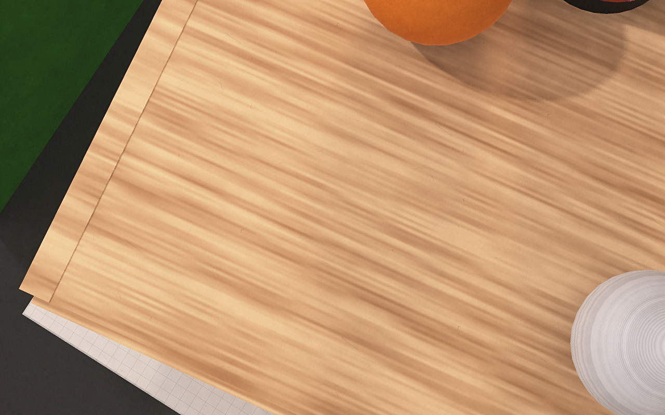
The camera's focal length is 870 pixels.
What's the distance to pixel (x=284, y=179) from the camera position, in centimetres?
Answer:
39.5 cm
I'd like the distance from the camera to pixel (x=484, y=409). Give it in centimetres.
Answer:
38.2 cm
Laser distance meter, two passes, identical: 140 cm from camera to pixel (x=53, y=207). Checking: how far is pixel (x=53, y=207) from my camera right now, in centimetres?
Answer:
140 cm
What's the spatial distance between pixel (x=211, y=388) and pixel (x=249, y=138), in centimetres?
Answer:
42.3 cm
